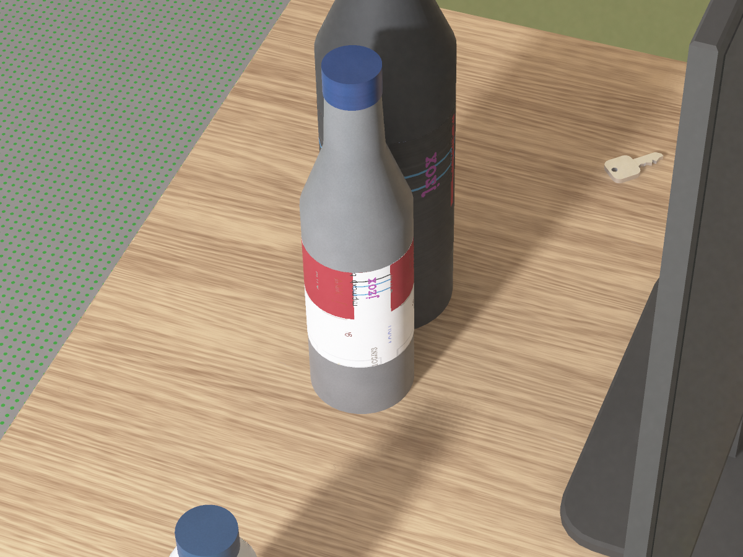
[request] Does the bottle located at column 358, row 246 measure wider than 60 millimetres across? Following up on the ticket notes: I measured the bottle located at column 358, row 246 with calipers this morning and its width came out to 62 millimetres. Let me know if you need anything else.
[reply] yes
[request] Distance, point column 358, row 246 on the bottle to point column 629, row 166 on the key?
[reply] 308 millimetres
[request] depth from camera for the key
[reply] 1282 millimetres
